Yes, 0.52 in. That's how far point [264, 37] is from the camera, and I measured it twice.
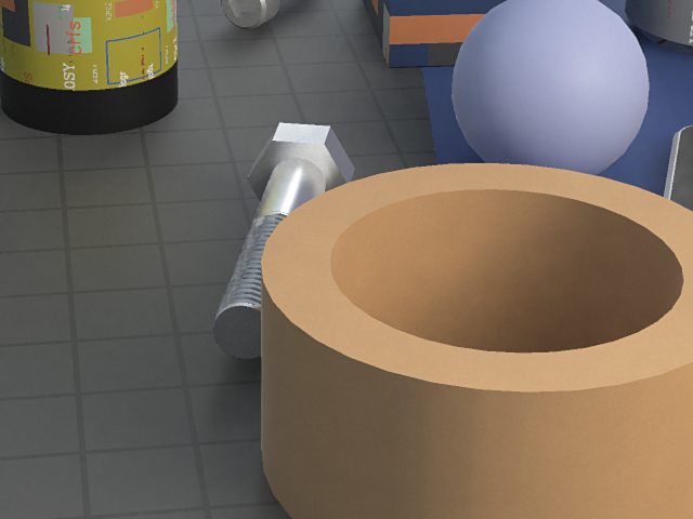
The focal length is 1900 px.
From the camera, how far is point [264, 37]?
That 0.52 in doesn't fit this picture. I'd estimate 26.2 in.

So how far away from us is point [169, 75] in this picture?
Approx. 23.5 in

